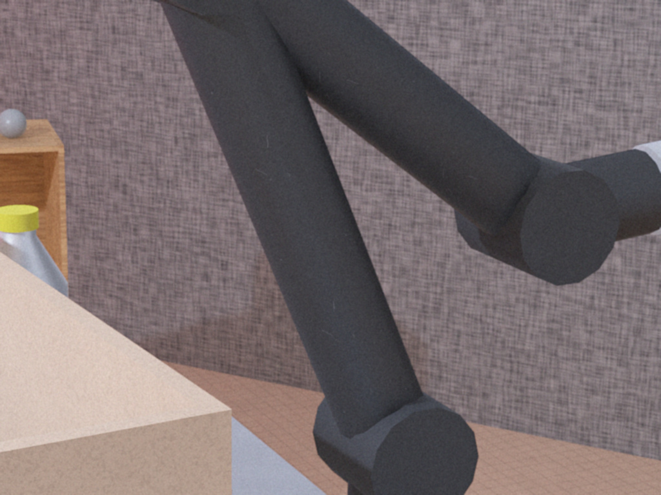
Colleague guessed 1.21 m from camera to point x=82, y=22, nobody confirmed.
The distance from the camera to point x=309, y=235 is 0.78 m.
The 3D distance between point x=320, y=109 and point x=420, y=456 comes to 3.06 m.
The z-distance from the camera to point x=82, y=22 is 4.15 m.
